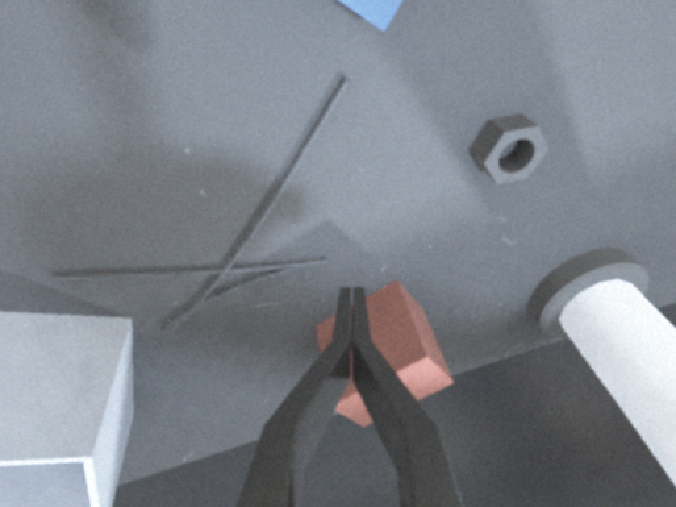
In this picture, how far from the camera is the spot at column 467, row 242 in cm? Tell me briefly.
Approximately 27.6 centimeters.
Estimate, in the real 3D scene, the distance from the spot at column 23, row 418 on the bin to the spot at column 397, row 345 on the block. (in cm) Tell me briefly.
Looks like 20.4 centimeters.
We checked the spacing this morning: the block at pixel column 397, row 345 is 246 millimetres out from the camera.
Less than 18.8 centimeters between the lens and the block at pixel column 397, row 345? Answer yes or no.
No
